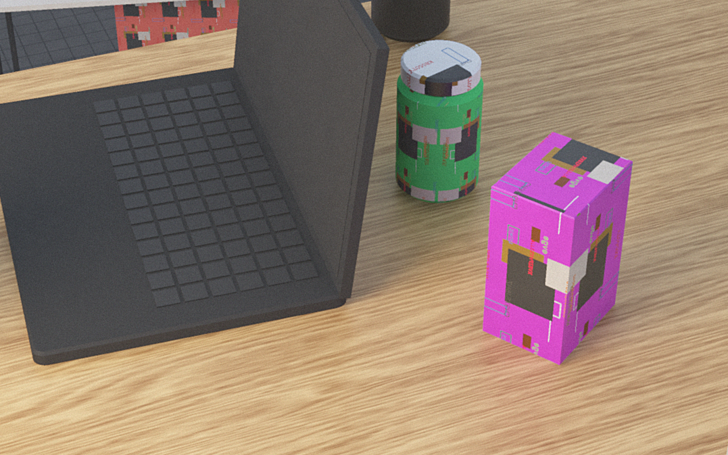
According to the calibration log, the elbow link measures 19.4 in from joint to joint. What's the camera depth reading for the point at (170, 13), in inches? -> That's 82.4 in.
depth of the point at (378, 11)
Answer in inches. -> Roughly 51.9 in.
